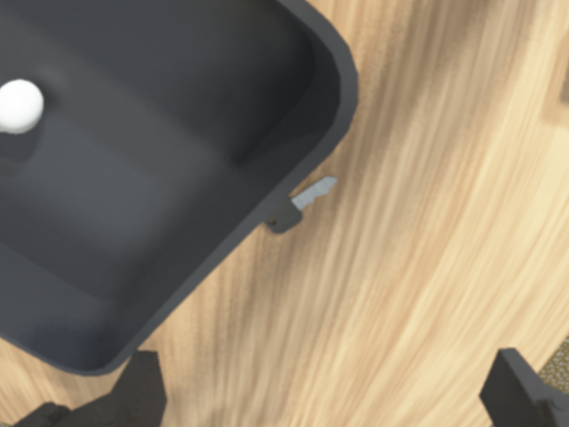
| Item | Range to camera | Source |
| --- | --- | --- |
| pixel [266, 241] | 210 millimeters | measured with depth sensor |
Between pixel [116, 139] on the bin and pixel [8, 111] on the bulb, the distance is 53 millimeters.
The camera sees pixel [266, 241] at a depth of 210 millimeters.
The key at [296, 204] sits 197 millimeters from the camera.
